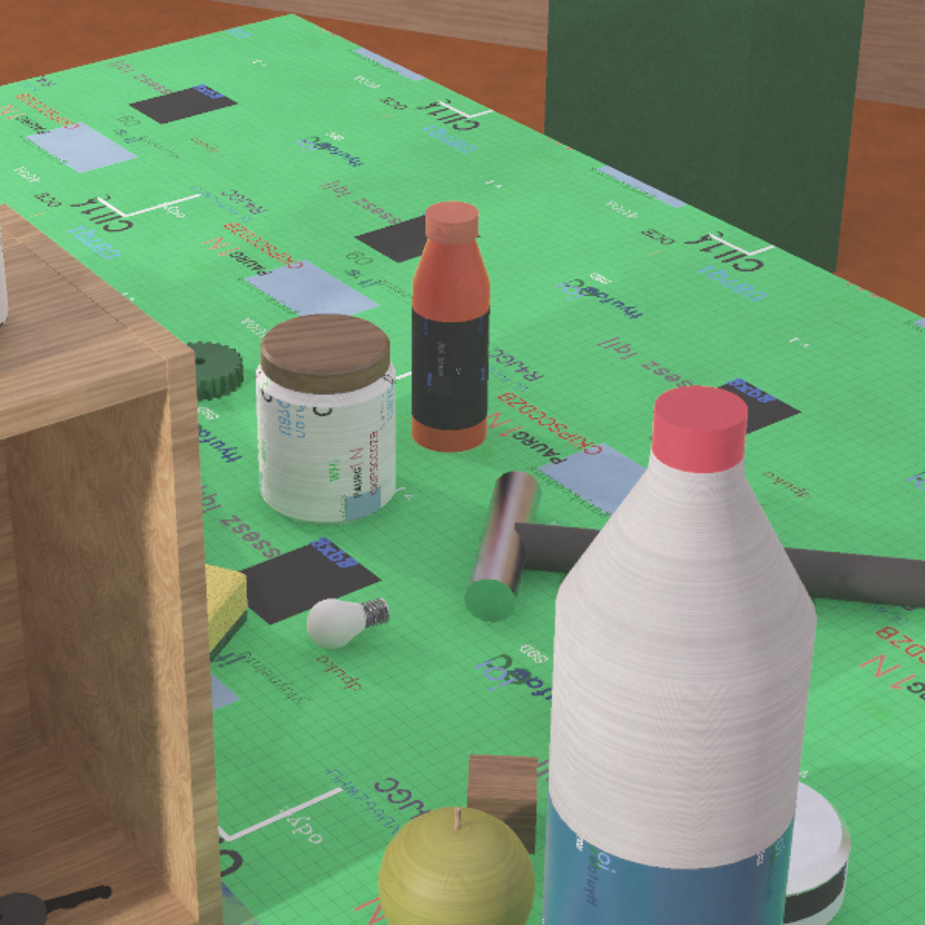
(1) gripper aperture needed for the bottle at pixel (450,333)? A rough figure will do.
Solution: Approx. 4 cm.
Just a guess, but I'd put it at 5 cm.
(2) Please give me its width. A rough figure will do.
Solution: Approx. 4 cm.
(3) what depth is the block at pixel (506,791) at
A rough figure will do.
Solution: Approx. 102 cm.
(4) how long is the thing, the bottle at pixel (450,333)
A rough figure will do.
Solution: Approx. 15 cm.
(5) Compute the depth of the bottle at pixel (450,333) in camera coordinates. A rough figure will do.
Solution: Approx. 130 cm.
